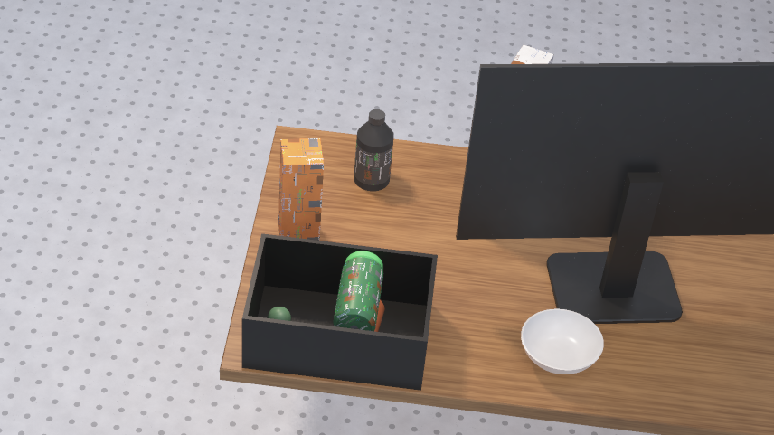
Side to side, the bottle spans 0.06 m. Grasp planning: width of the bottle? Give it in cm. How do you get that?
True size ≈ 6.0 cm (your figure)
There's nothing to calculate: the width is 6.0 cm.
